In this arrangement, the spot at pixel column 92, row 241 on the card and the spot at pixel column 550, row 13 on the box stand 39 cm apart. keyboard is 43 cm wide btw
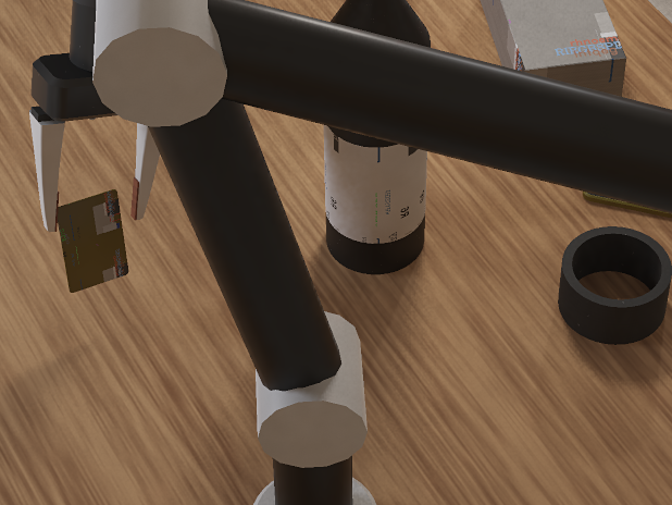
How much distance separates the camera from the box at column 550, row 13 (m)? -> 1.4 m from the camera.
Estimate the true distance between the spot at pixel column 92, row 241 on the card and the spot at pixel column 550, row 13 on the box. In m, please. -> It comes to 0.39 m.
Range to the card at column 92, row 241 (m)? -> Depth: 1.23 m.
